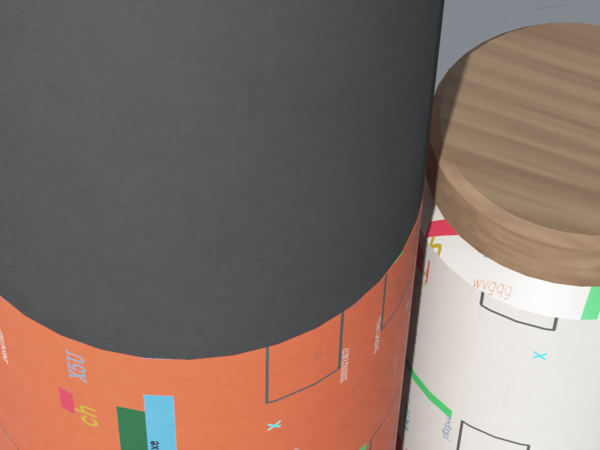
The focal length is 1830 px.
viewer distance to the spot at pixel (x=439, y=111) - 36 centimeters
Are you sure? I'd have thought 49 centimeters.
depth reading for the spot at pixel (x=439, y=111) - 36 centimeters
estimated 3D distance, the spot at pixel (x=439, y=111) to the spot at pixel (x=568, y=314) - 5 centimeters
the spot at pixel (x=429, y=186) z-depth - 36 centimeters
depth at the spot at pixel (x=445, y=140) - 35 centimeters
